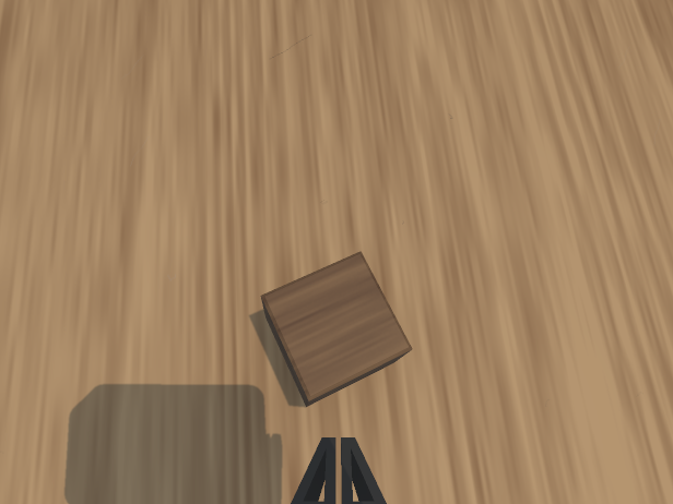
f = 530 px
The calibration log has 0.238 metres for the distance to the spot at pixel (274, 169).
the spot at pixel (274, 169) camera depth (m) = 0.238
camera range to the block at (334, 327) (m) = 0.177
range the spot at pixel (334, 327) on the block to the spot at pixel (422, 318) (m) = 0.057
